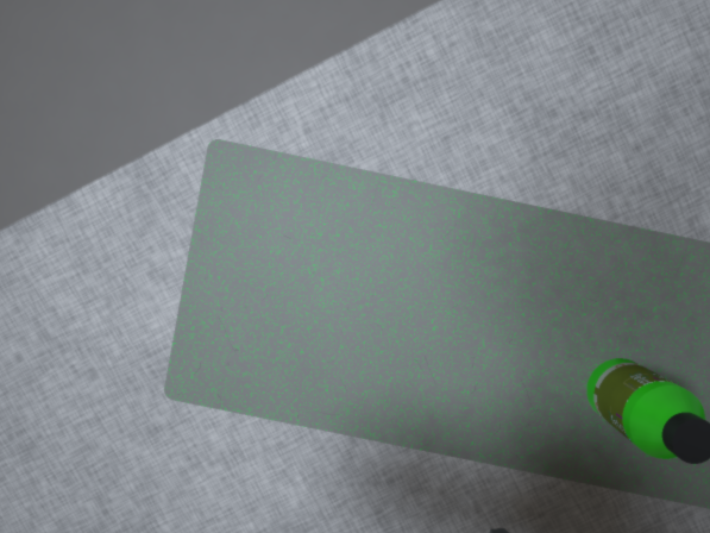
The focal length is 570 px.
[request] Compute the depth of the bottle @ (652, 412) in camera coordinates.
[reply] 38.4 cm.
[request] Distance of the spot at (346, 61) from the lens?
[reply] 45.1 cm.
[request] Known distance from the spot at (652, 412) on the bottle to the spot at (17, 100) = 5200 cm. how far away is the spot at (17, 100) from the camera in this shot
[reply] 106.4 cm.
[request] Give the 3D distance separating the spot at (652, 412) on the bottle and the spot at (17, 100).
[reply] Roughly 115 cm. The 5200 cm figure must have the wrong number or unit.
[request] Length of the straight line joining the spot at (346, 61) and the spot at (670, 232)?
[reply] 29.7 cm.
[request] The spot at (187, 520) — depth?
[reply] 48.7 cm.
